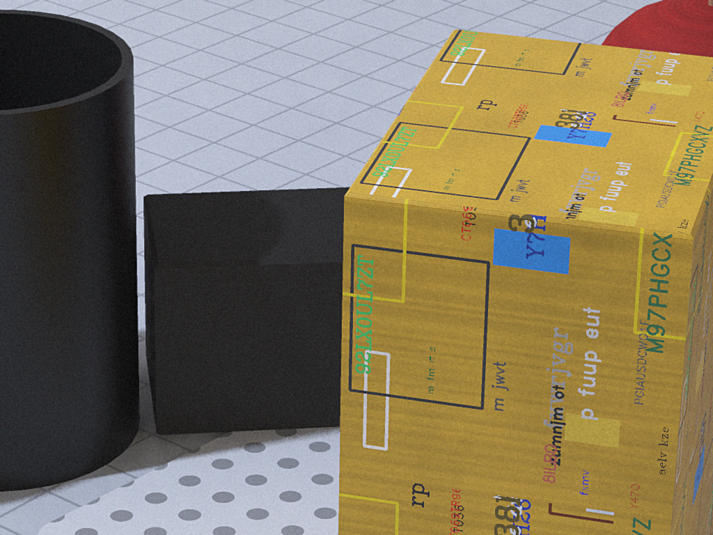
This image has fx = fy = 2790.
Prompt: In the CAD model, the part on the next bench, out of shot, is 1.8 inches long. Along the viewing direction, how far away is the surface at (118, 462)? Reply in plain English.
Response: The camera is 30.5 inches from the surface at (118, 462).

